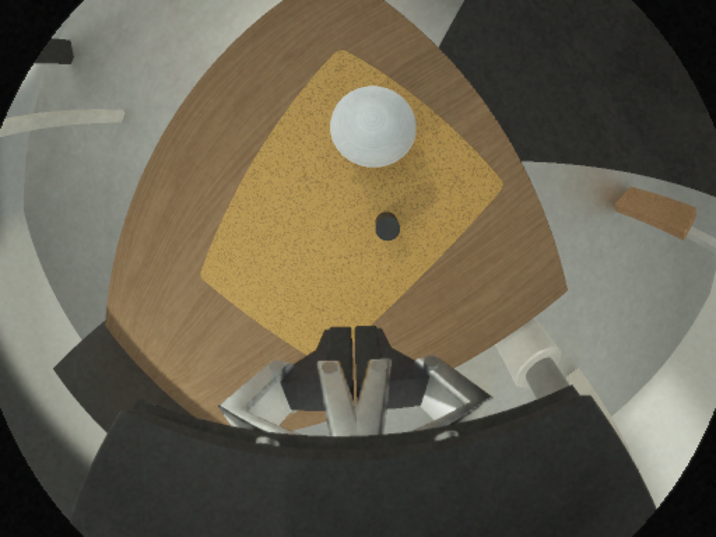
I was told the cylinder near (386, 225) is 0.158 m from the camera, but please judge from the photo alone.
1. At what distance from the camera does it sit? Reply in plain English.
Looks like 0.204 m.
